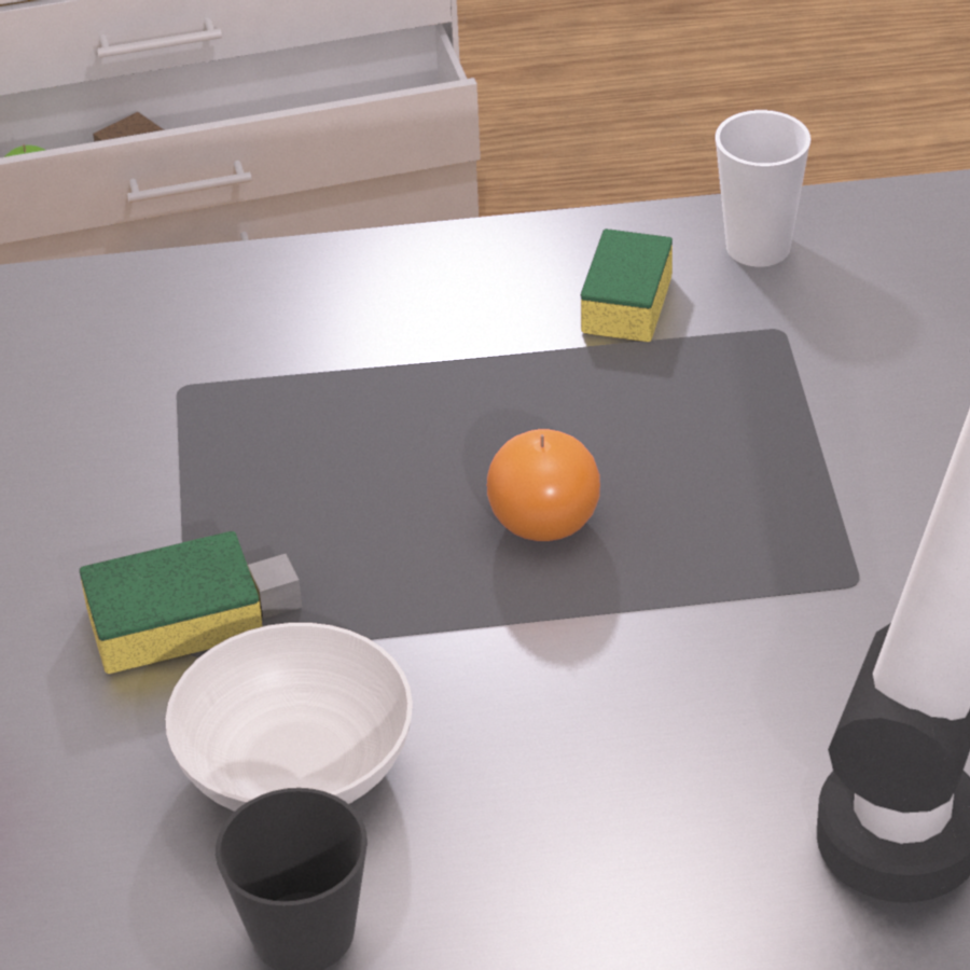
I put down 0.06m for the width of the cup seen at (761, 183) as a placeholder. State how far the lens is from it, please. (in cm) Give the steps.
Actual size ≈ 6.2 cm
Endpoints: (721, 189), (801, 189)
Apparent size = 801 - 721 = 80 px
Focal length ≈ 2660 px
Distance from the camera = focal length · actual size / apparent size = 2660 · 6.2 / 80 = 206.2 cm
